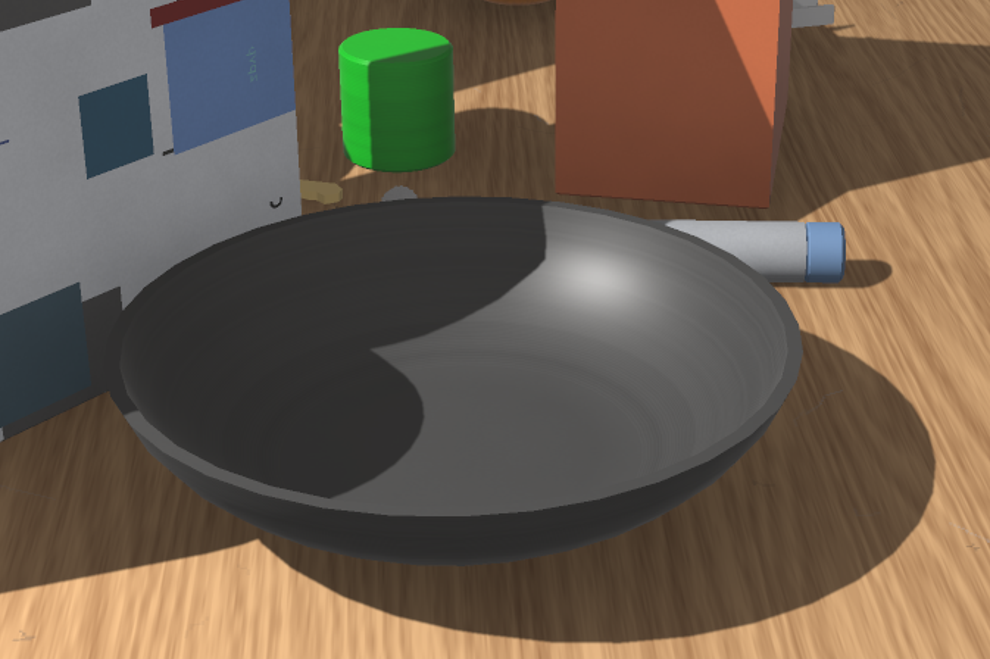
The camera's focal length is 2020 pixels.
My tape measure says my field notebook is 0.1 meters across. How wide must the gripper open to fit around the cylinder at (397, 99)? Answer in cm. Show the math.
Depth ≈ 54.9 cm
Edges: (342, 102), (453, 97)
Apparent span = √((453 - 342)² + (102 - 97)²) = 111 px
Physical span = depth · apparent span / focal length = 54.9 · 111 / 2020 = 3.0 cm
